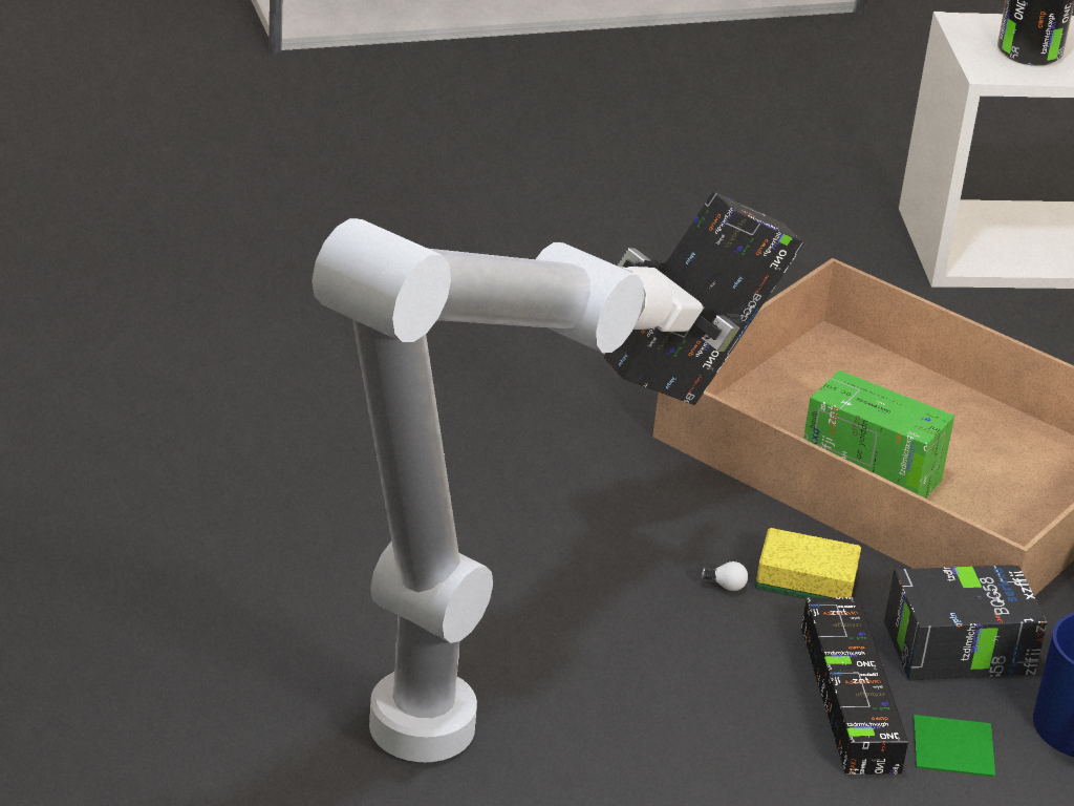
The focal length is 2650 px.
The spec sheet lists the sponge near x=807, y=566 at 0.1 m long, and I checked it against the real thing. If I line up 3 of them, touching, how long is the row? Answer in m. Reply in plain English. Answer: That comes to 0.3 m.
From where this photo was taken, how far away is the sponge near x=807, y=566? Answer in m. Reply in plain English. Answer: It's 2.79 m away.
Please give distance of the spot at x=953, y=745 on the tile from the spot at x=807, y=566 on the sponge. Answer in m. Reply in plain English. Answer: 0.27 m
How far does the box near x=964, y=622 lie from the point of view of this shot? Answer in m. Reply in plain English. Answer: That's 2.68 m.
